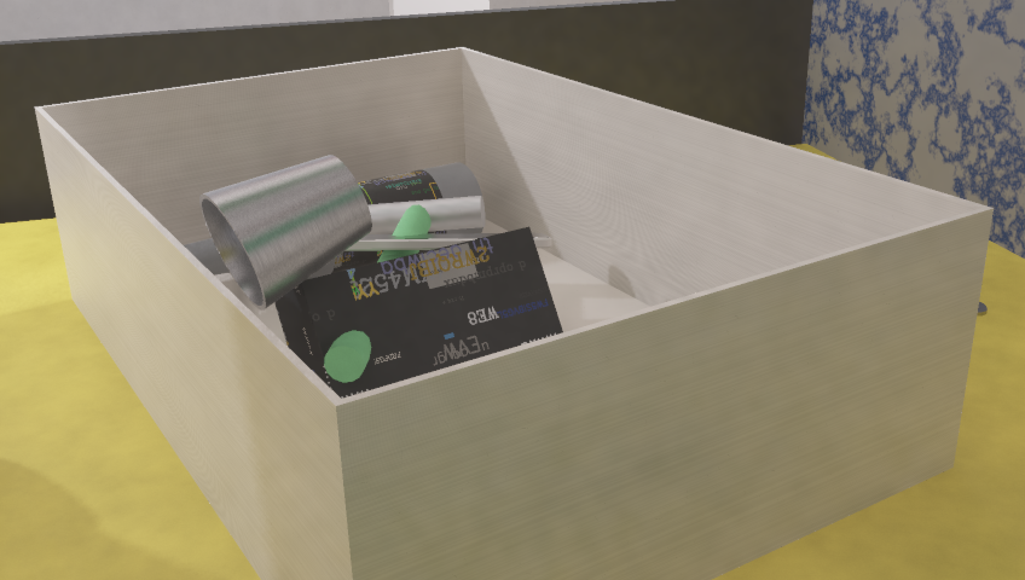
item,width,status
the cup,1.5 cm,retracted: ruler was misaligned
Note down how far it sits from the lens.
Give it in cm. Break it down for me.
Real size ~ 6.4 cm
Edge pixels: (263, 175), (317, 270)
Size in pixels = sqrt((317 - 263)**2 + (270 - 175)**2) = 109 px
Focal length ~ 1110 px
Distance from the camera = focal length * real size / size in pixels = 1110 * 6.4 / 109 = 65.2 cm
